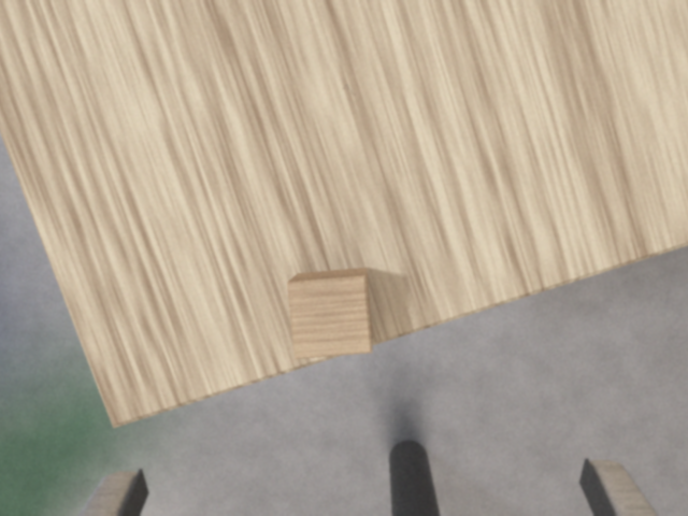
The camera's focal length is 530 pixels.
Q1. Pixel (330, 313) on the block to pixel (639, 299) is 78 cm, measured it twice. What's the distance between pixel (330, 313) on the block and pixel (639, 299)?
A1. Measured point to point, pixel (330, 313) on the block and pixel (639, 299) are 78 cm apart.

